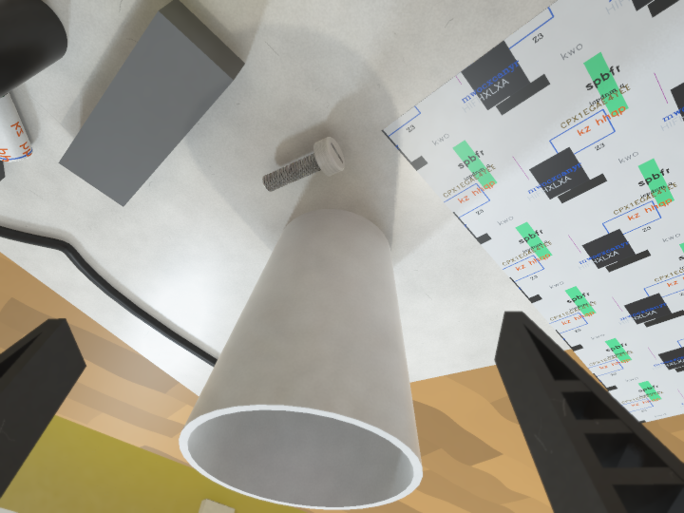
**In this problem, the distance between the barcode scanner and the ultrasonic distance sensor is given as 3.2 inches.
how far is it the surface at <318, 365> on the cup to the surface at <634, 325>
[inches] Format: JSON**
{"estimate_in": 8.1}

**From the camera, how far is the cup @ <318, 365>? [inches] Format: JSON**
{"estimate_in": 5.6}

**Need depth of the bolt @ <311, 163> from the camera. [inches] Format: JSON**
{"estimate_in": 7.5}

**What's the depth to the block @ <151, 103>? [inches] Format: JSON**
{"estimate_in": 6.7}

